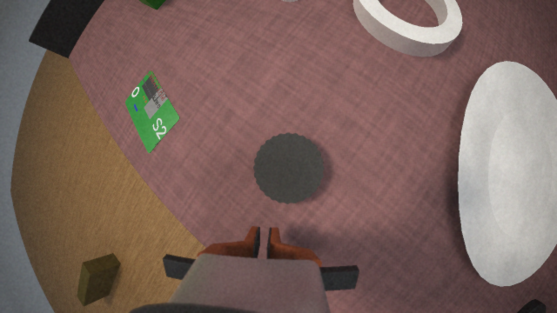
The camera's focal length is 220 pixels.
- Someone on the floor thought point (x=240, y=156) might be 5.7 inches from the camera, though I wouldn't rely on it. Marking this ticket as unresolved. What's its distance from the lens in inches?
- approximately 7.2 inches
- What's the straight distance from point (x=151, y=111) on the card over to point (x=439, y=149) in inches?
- approximately 11 inches
